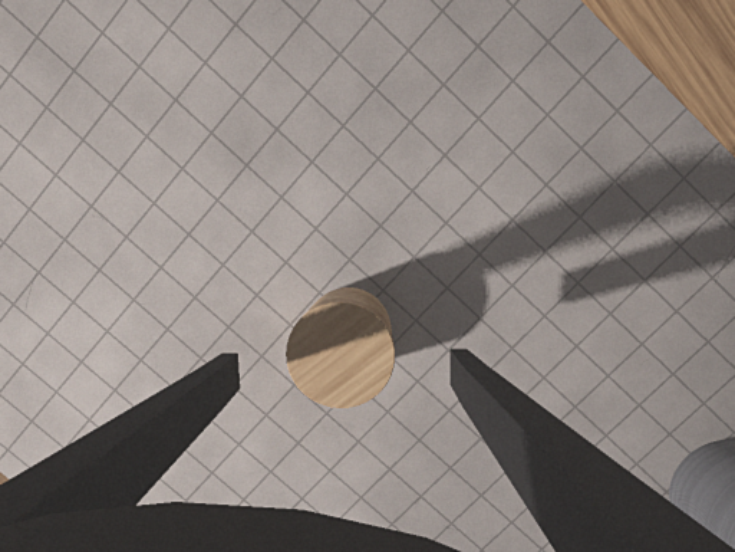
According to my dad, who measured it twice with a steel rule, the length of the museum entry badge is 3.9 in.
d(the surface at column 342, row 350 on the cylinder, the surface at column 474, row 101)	5.4 in
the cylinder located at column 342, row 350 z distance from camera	5.6 in
